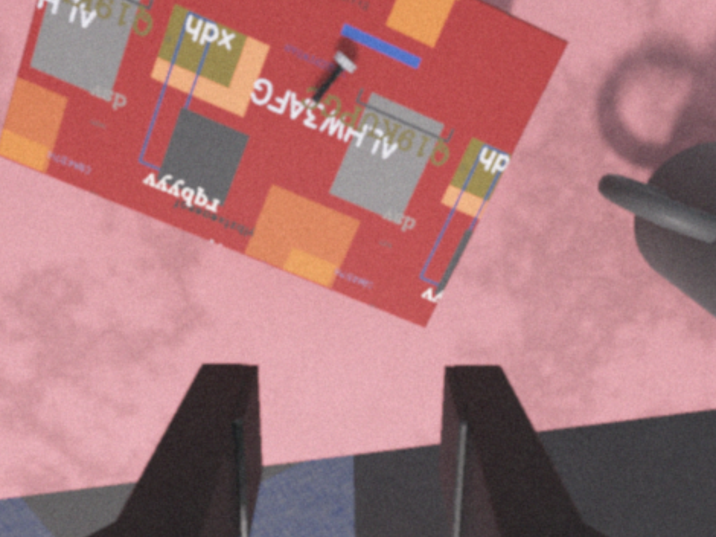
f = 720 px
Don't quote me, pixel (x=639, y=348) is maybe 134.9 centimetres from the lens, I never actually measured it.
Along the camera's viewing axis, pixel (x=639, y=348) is 36 centimetres out.
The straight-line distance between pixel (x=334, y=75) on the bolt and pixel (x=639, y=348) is 22.6 centimetres.
